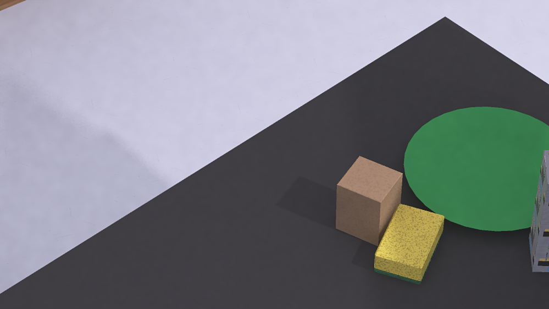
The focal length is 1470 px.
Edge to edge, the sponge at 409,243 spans 0.07 metres.
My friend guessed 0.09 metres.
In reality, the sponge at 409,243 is 0.07 metres wide.
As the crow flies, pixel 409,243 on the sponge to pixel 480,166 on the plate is 0.21 metres.
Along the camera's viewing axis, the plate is 2.1 metres out.
